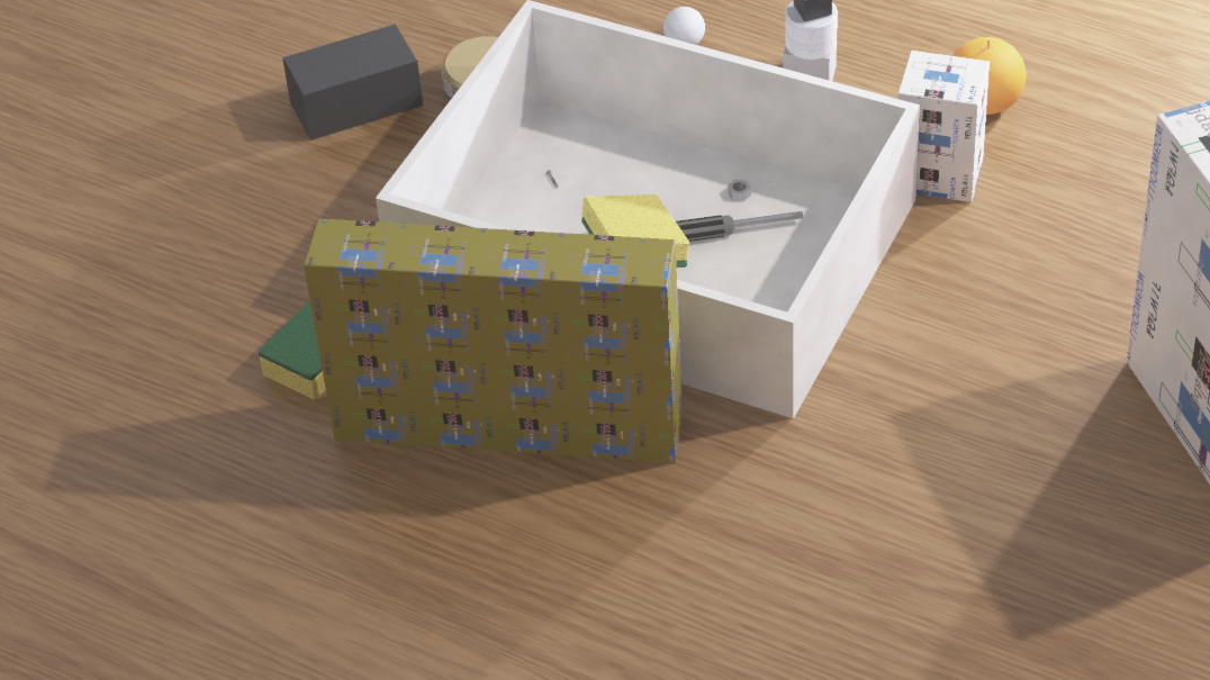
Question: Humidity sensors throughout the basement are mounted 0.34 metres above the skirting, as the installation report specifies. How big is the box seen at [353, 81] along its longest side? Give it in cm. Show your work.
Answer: Distance ~ 261.0 cm
Endpoints: (290, 101), (416, 62)
Apparent size = sqrt((416 - 290)**2 + (101 - 62)**2) = 132 px
Focal length ~ 2700 px
Actual size = distance * apparent size / focal length = 261.0 * 132 / 2700 = 12.8 cm
